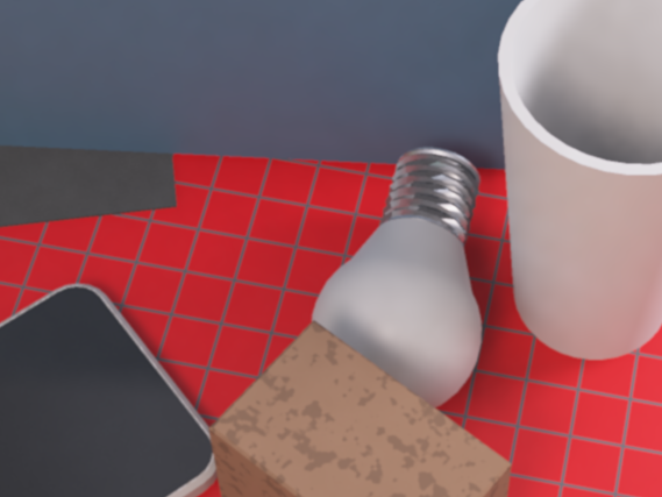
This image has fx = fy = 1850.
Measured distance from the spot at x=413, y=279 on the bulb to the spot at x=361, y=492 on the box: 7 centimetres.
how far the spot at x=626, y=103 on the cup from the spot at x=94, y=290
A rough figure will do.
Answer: 15 centimetres.
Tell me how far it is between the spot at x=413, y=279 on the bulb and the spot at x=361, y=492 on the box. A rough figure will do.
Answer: 7 centimetres.
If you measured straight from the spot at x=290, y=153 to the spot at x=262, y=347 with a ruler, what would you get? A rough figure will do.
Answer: 6 centimetres.
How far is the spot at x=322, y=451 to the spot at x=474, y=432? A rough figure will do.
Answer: 8 centimetres.
